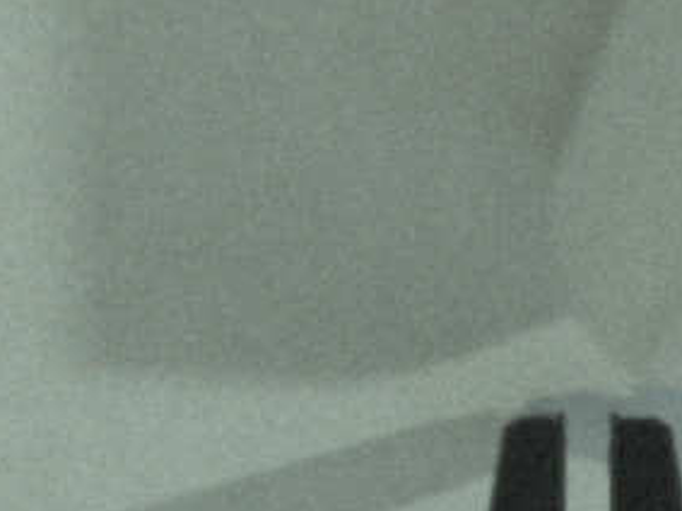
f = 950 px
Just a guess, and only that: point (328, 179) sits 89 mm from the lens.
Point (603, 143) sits 62 mm from the camera.
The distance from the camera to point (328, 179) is 80 mm.
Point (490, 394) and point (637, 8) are 51 mm apart.
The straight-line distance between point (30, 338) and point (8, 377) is 6 mm.
